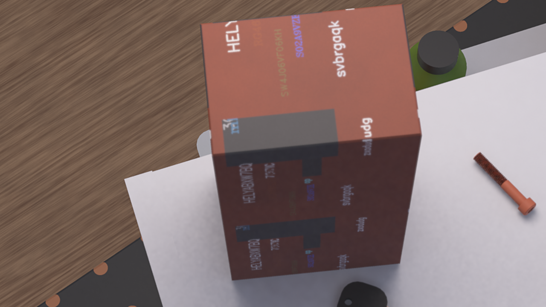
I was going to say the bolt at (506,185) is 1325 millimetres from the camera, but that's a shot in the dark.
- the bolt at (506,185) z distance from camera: 862 millimetres
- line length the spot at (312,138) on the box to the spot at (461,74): 503 millimetres
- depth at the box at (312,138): 683 millimetres
